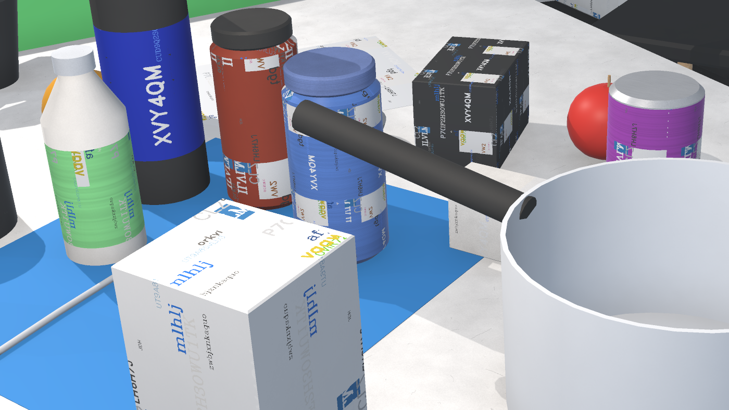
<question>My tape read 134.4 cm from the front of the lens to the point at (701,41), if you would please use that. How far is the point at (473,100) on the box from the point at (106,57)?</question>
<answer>Around 22.1 cm.</answer>
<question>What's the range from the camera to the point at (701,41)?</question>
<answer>134.4 cm.</answer>
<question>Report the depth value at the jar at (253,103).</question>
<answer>Around 68 cm.</answer>
